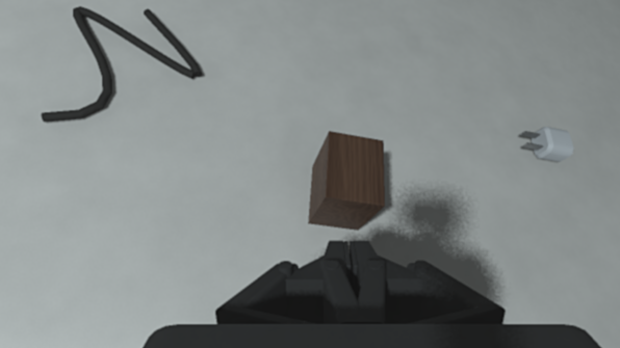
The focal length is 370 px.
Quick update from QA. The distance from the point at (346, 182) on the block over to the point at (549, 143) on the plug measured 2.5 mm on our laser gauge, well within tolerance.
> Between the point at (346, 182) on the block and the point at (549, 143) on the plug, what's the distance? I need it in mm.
Roughly 216 mm. The 2.5 mm figure must have the wrong number or unit.
